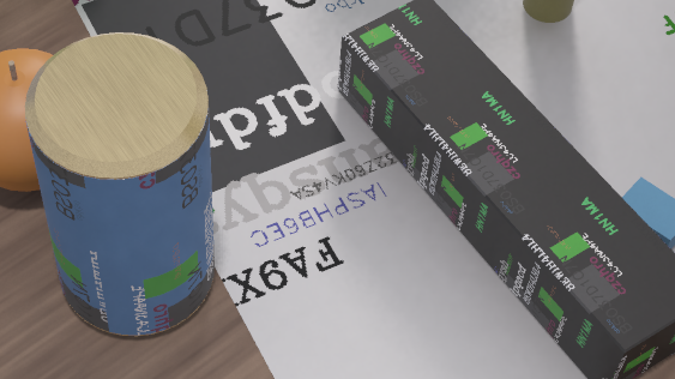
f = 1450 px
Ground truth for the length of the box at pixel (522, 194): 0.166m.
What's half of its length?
0.083m

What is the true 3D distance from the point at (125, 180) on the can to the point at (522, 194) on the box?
0.155m

